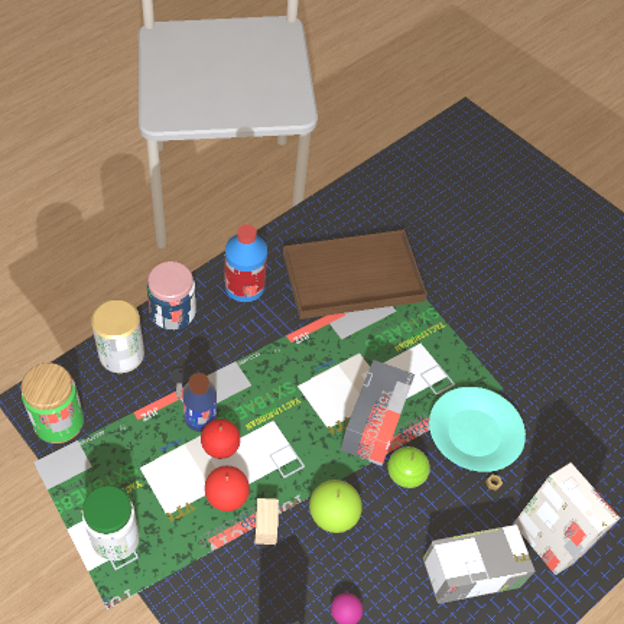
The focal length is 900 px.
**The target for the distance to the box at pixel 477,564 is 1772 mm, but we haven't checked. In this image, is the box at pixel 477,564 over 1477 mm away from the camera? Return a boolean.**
False

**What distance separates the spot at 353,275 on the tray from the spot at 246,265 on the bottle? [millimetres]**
217 mm.

